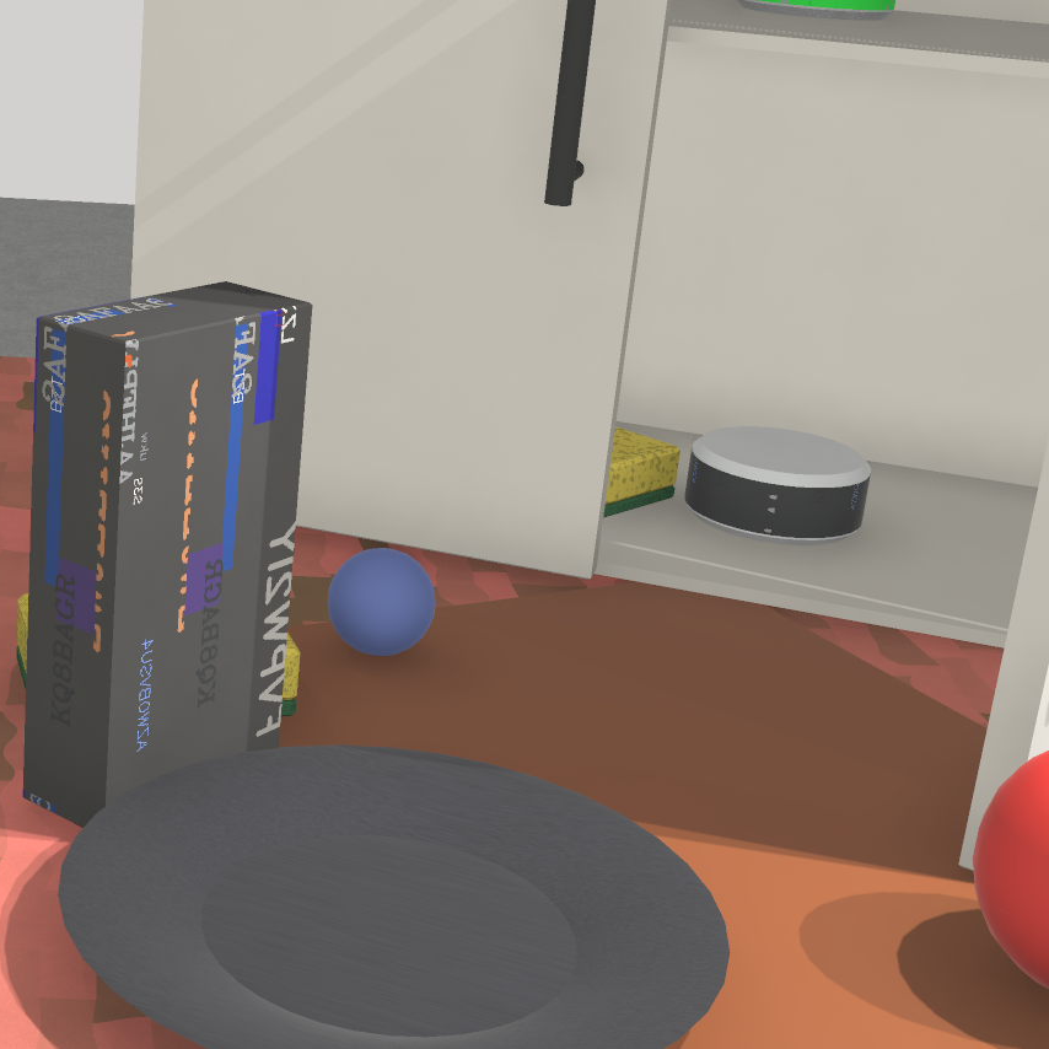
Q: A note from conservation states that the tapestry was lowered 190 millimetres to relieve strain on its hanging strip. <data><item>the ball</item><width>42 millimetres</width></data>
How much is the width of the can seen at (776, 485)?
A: 84 millimetres
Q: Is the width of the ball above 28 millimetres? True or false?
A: True.
